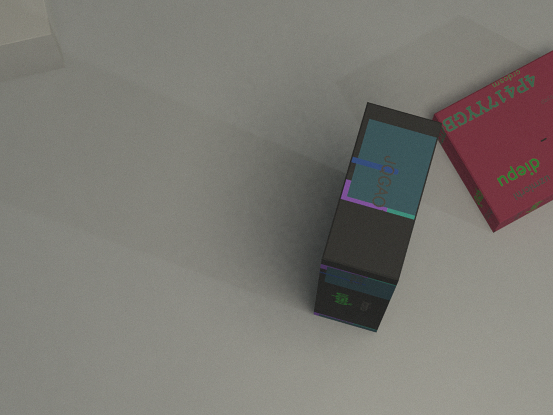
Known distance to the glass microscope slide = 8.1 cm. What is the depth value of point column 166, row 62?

Approx. 94.4 cm.

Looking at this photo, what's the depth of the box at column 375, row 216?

Approx. 74.5 cm.

